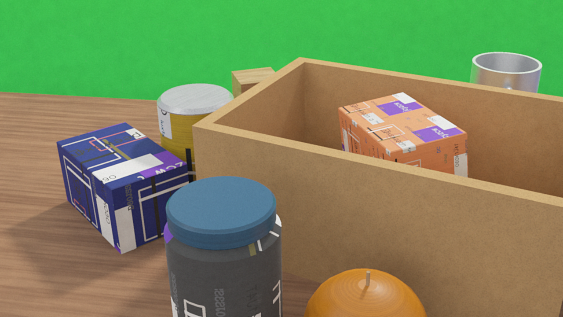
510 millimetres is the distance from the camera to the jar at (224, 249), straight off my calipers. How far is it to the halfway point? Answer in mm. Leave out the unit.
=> 255
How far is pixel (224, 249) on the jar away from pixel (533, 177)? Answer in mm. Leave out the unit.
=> 460
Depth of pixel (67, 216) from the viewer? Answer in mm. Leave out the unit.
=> 831
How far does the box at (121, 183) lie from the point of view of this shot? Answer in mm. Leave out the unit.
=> 726
